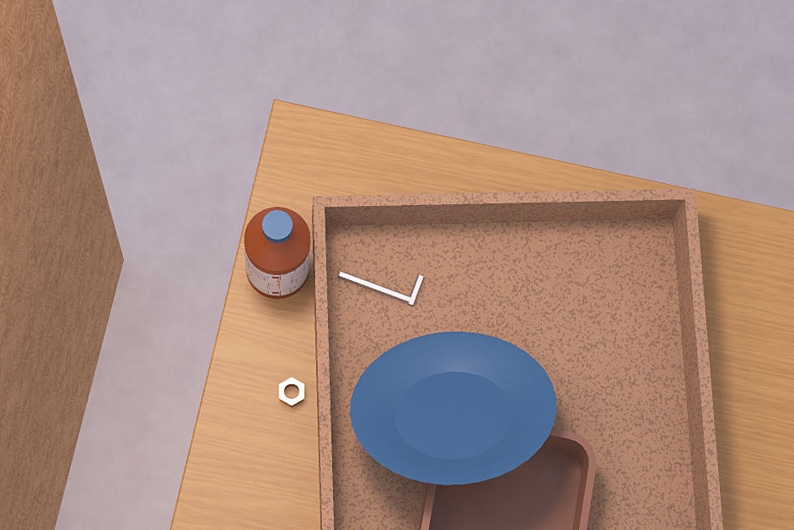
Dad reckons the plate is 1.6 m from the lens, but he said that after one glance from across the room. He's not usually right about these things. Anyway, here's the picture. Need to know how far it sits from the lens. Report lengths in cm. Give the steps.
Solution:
Physical size ≈ 20.7 cm
Edge pixels: (350, 408), (555, 408)
Apparent size = 555 − 350 = 205 px
Focal length ≈ 2040 px
Distance from the camera = focal length × physical size / apparent size = 2040 × 20.7 / 205 = 206.0 cm
